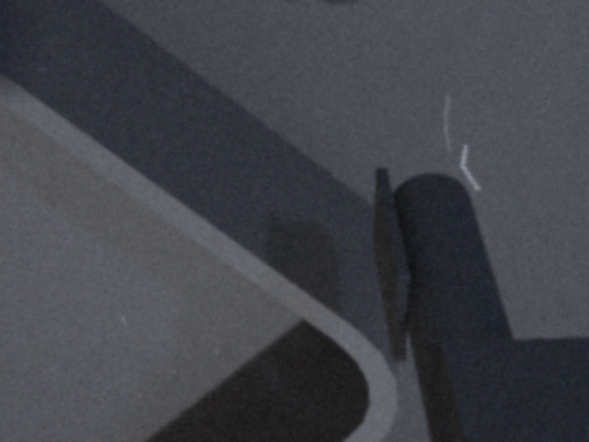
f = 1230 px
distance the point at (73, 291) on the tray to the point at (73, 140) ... 3 in
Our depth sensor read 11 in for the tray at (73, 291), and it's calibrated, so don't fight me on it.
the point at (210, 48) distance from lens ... 9 in
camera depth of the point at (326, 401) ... 10 in
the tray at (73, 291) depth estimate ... 11 in
